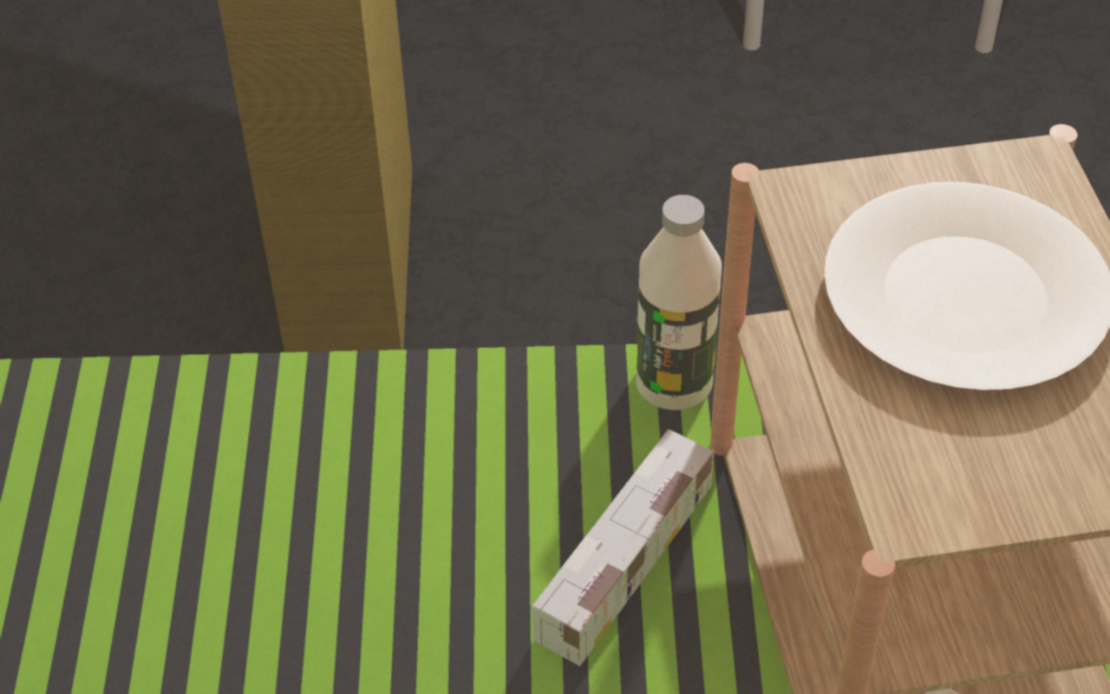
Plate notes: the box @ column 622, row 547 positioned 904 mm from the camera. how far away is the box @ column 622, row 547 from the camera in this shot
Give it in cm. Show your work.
Depth ~ 90.4 cm (given)
There's nothing to calculate: the depth is 90.4 cm.
